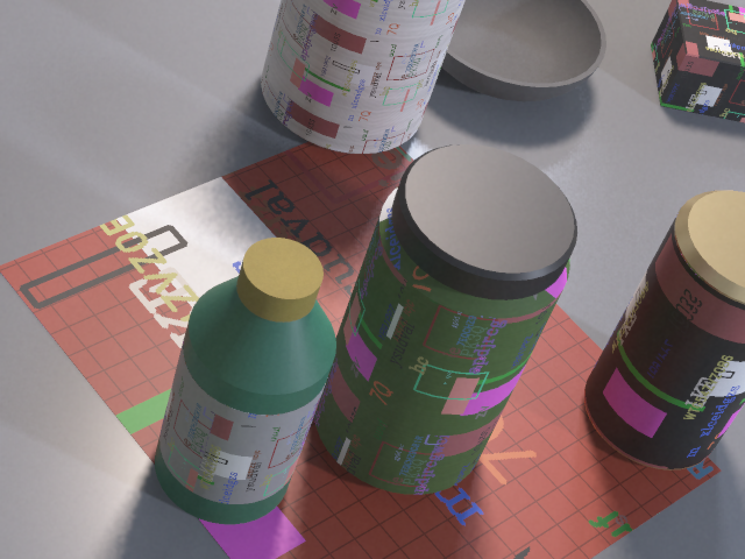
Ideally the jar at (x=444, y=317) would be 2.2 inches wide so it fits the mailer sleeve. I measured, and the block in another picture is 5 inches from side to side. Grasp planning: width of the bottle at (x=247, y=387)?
around 2.2 inches
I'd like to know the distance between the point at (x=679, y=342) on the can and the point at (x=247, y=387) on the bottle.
around 7.6 inches
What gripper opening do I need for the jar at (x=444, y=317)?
around 2.9 inches
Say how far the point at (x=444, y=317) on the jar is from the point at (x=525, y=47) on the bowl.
around 13.7 inches
